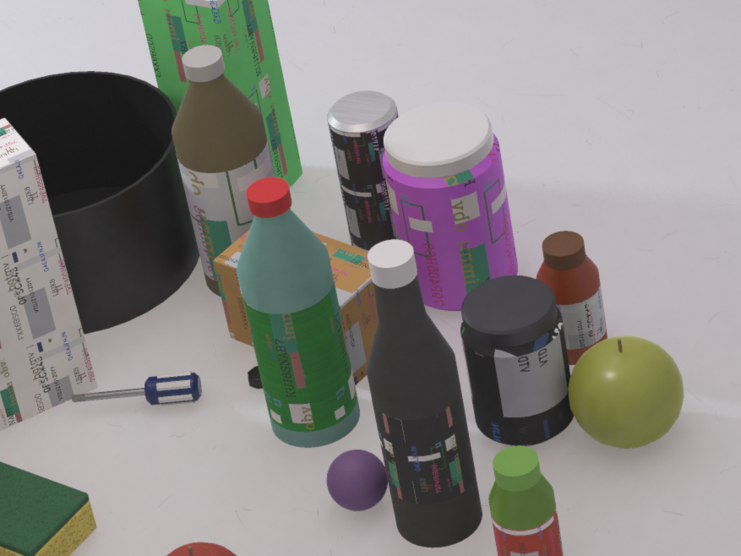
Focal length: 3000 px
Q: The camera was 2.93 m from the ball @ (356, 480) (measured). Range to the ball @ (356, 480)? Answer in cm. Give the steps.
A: Distance from the camera = 293.0 cm (from the question)
There's nothing to calculate: the depth is 293.0 cm.
